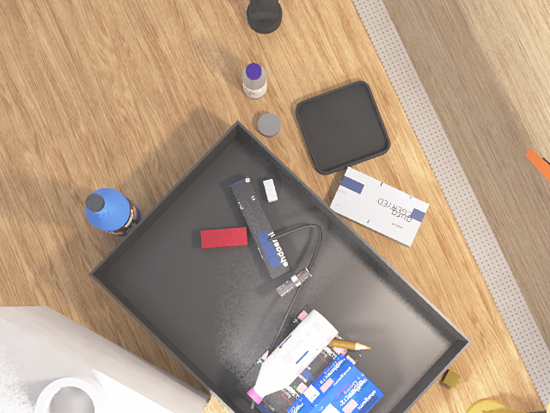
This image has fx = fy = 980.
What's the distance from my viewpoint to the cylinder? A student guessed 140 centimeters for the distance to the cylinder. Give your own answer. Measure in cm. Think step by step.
Real size ≈ 4.3 cm
Edges: (258, 125), (279, 125)
Apparent size = 279 - 258 = 21 px
Distance = focal length * real size / apparent size = 980 * 4.3 / 21 = 200.7 cm
